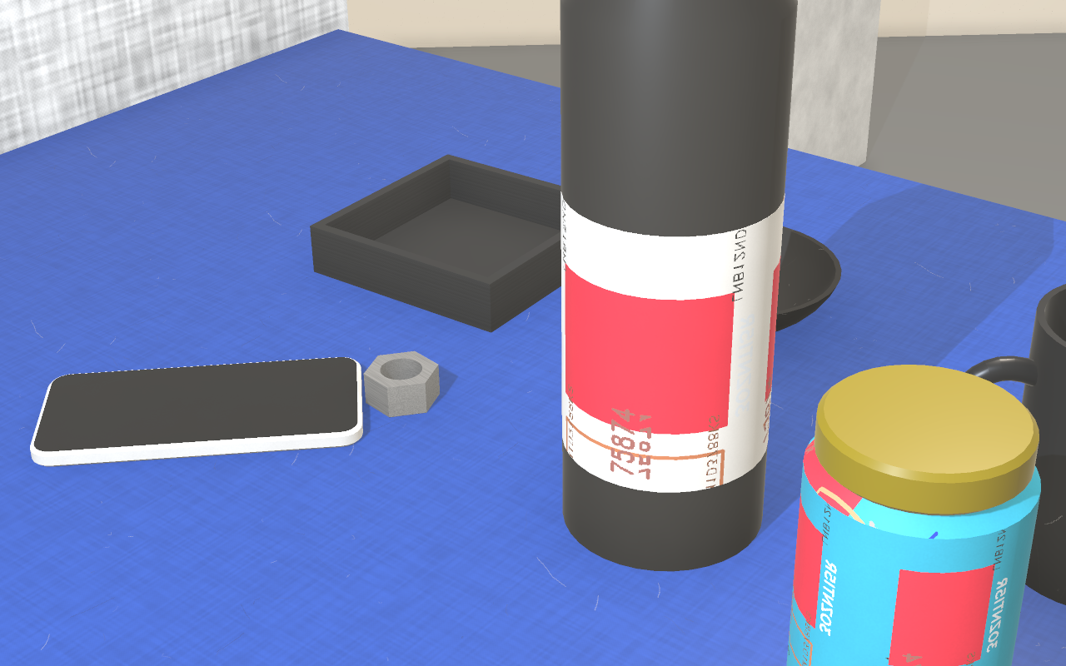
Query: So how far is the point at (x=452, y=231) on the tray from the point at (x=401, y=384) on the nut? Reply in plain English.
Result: A straight line from the point at (x=452, y=231) on the tray to the point at (x=401, y=384) on the nut would be 20 cm long.
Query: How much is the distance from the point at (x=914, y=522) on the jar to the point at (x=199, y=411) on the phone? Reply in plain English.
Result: Between the point at (x=914, y=522) on the jar and the point at (x=199, y=411) on the phone, the distance is 40.4 cm.
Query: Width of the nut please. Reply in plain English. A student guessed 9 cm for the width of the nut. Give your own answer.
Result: The width of the nut is 3.6 cm.
